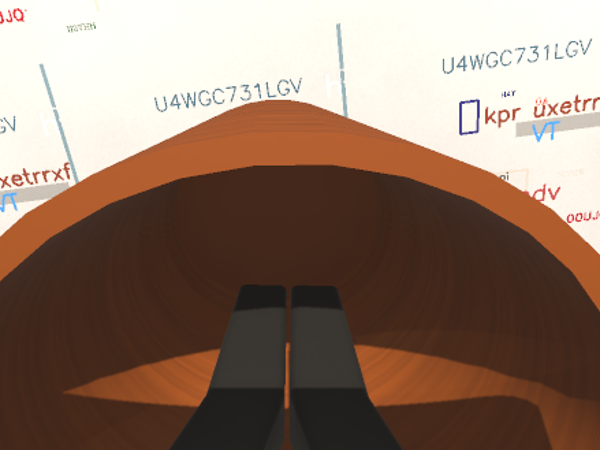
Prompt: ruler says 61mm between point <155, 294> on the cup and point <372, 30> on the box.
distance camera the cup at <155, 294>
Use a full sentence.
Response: The cup at <155, 294> is at a depth of 83mm.

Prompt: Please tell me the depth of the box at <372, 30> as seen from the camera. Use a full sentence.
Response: Measured from the camera, the box at <372, 30> is 84mm away.

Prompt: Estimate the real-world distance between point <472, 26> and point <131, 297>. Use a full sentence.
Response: The Euclidean distance from point <472, 26> to point <131, 297> measures 76mm.

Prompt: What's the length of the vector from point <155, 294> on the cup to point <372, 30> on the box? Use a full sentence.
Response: The straight-line distance between point <155, 294> on the cup and point <372, 30> on the box is 61mm.

